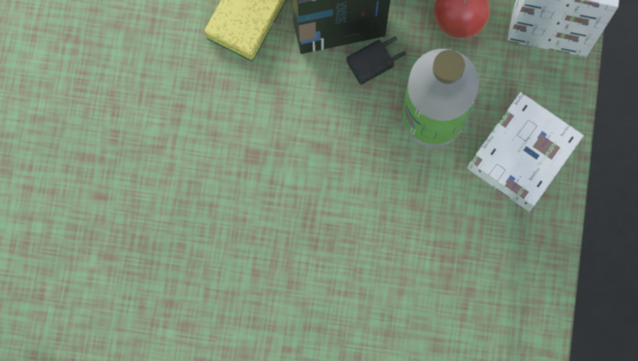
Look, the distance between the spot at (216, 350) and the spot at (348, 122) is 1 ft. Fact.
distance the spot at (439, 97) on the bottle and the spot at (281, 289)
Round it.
1 ft
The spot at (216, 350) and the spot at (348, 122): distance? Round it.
1 ft
